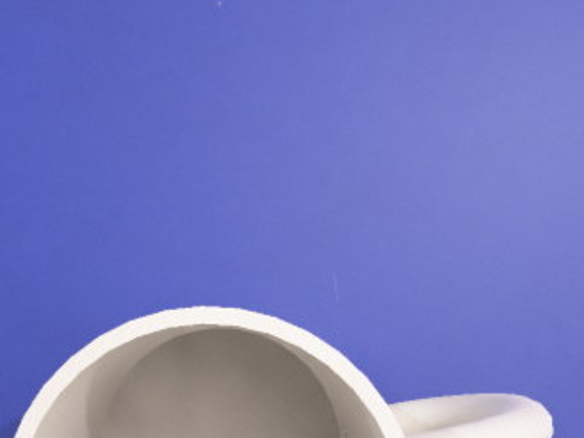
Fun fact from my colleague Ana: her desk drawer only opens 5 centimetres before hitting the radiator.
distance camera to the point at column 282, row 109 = 27 centimetres
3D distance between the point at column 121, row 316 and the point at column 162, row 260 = 2 centimetres
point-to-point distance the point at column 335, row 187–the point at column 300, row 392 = 6 centimetres
